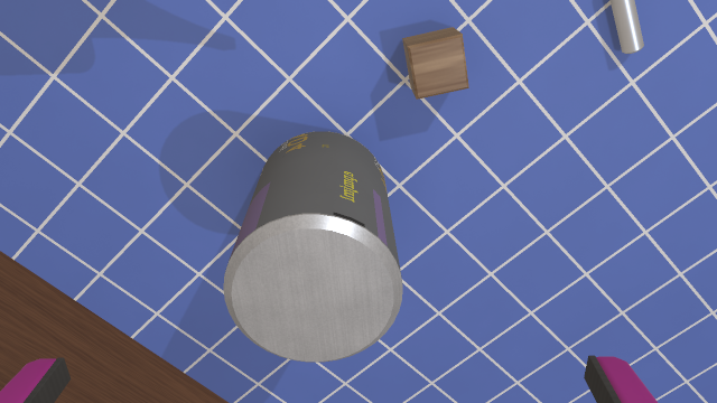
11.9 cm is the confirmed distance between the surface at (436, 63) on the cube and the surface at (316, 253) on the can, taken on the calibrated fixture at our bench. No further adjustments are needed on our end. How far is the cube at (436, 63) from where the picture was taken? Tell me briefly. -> Depth: 26.5 cm.
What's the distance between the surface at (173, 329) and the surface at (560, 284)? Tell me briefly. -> I get 26.9 cm.
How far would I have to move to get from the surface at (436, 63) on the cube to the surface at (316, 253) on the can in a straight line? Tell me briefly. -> It's 11.9 cm, as stated.
